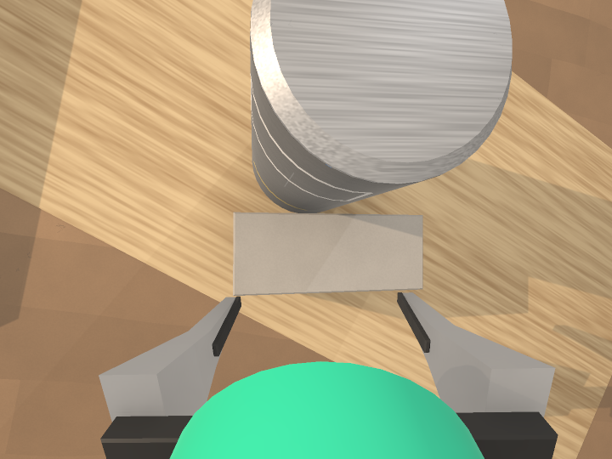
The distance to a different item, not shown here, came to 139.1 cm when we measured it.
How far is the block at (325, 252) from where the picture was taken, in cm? 13.5 cm
